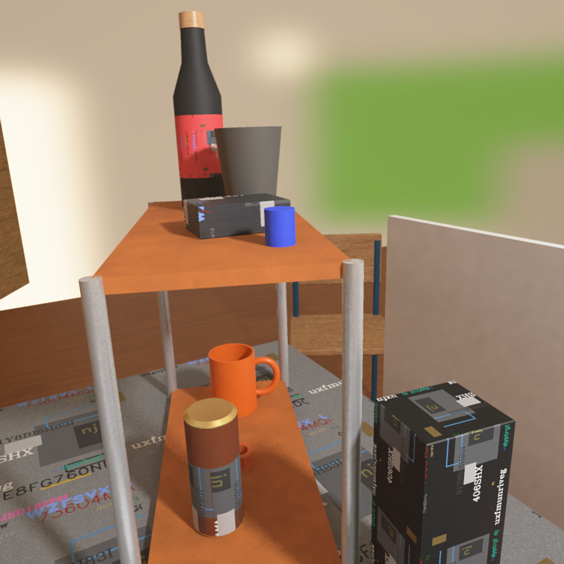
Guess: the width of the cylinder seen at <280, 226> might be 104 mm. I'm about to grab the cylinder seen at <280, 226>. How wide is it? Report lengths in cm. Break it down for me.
Distance from the camera ≈ 42.1 cm
Endpoints: (264, 227), (294, 226)
Apparent span = √((294 − 264)² + (227 − 226)²) = 30 px
Focal length ≈ 510 px
True span = distance from the camera × apparent span ÷ focal length = 42.1 × 30 ÷ 510 = 2.5 cm
